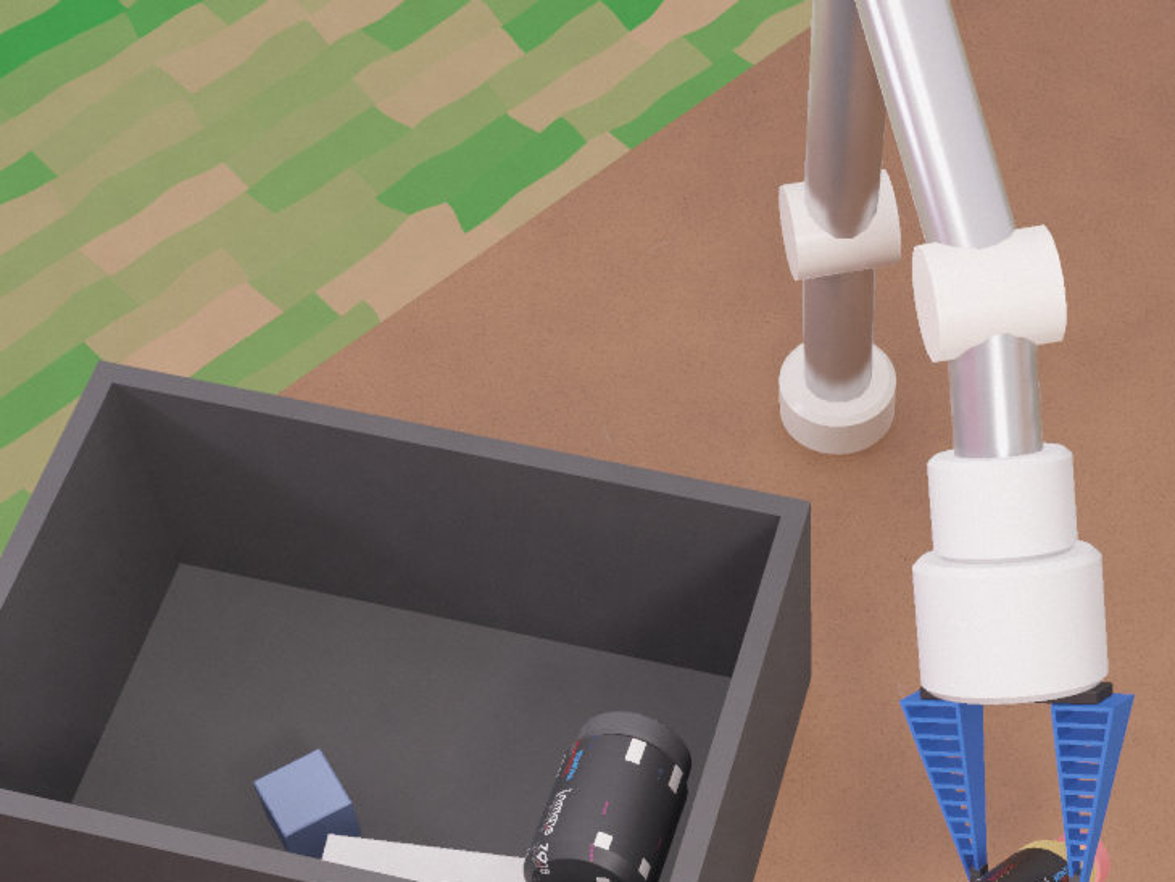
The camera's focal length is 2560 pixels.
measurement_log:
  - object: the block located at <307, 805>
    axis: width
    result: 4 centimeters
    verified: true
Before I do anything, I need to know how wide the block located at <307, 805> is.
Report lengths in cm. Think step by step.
Real size = 4.0 cm (given)
So the width is 4.0 cm.
